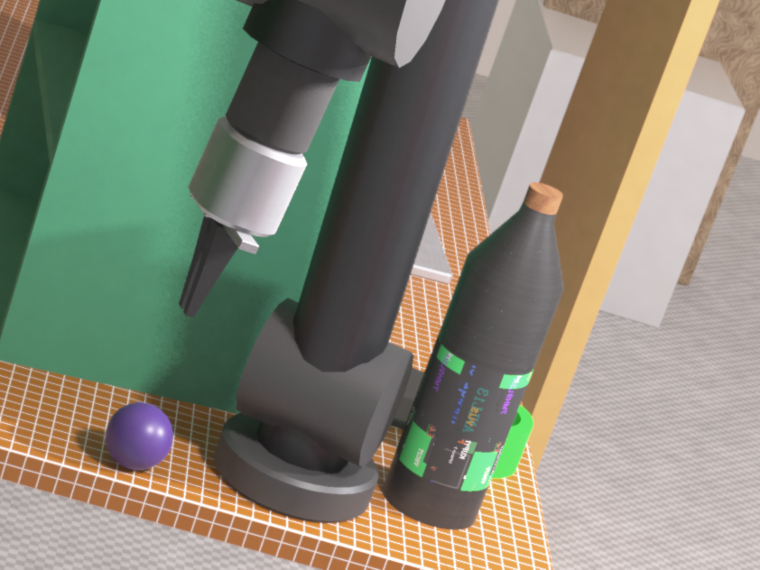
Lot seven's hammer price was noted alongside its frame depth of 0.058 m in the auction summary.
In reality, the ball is 0.05 m wide.
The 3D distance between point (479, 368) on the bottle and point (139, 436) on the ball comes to 0.3 m.
